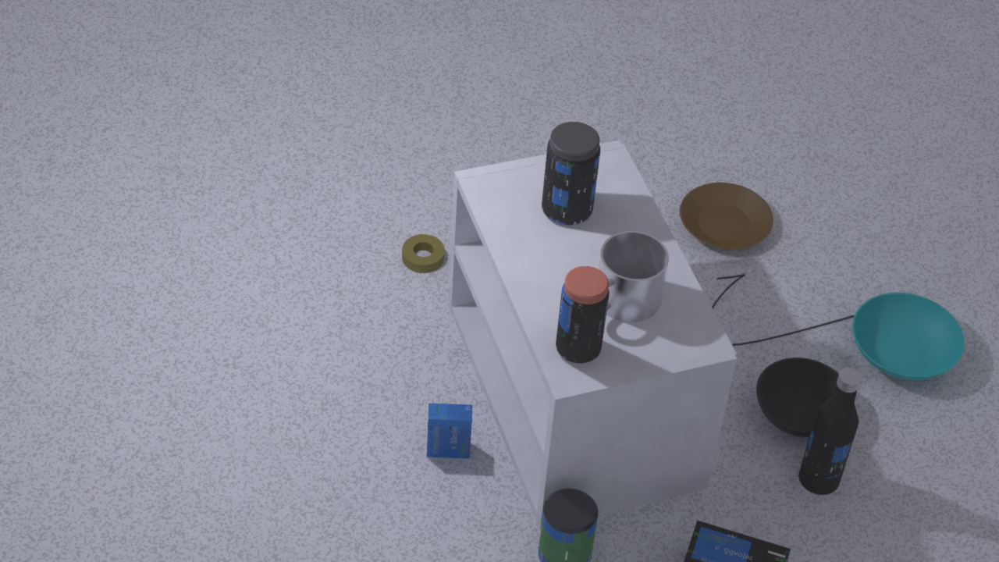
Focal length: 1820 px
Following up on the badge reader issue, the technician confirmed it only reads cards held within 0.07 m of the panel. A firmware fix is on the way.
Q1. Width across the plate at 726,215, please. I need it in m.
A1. Roughly 0.15 m.

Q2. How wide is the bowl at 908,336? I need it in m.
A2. About 0.17 m across.

